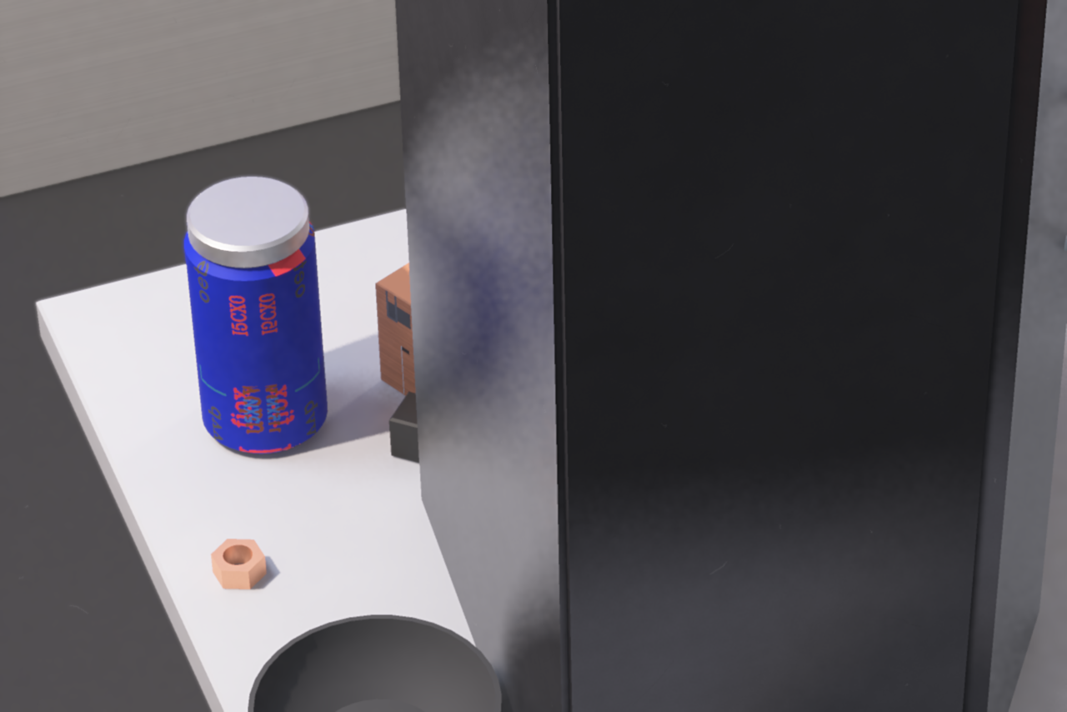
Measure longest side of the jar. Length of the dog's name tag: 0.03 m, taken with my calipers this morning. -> 0.16 m
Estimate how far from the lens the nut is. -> 1.98 m
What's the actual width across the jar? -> 0.07 m
